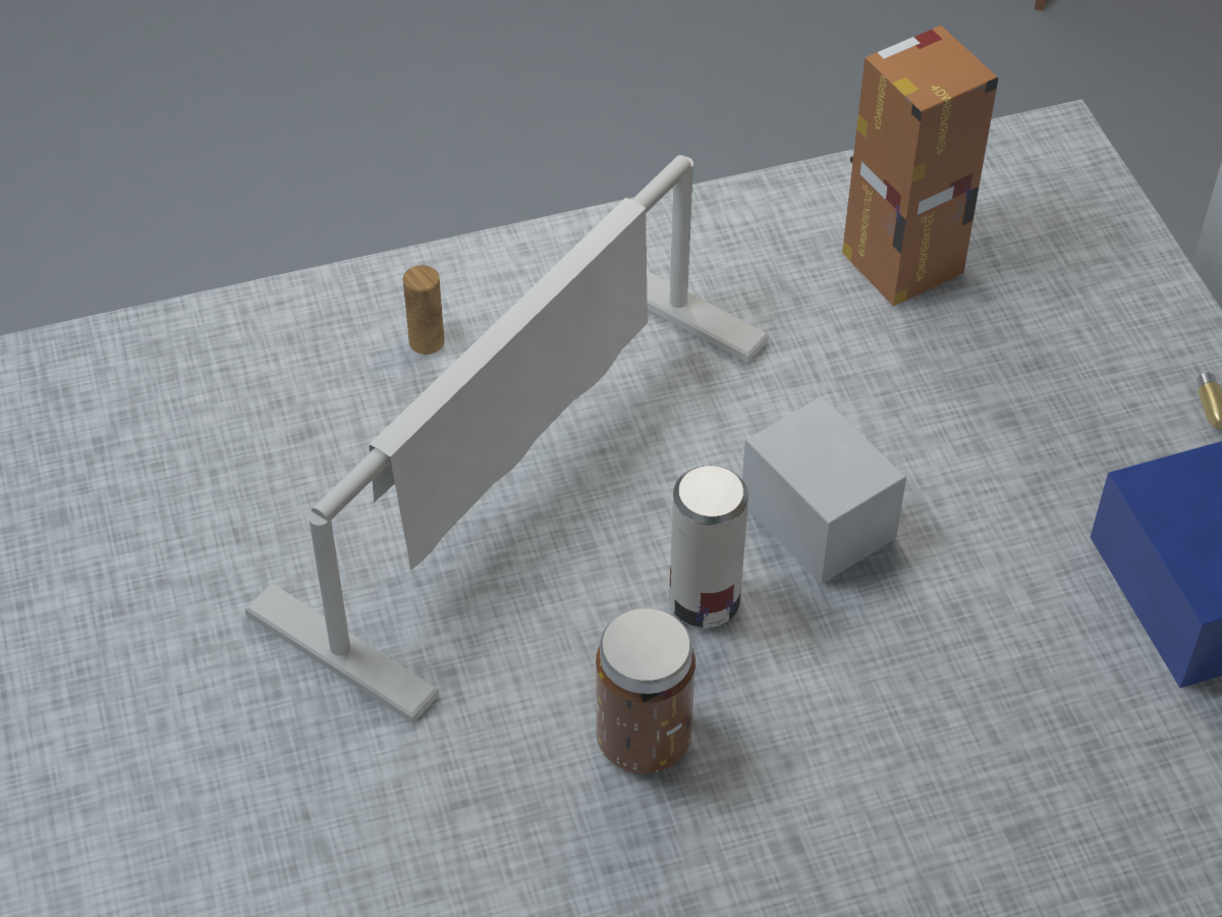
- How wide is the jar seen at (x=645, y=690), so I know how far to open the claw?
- 0.07 m
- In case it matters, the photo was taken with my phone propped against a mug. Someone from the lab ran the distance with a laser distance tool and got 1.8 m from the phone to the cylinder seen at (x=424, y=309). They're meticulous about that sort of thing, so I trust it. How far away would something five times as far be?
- 9 m
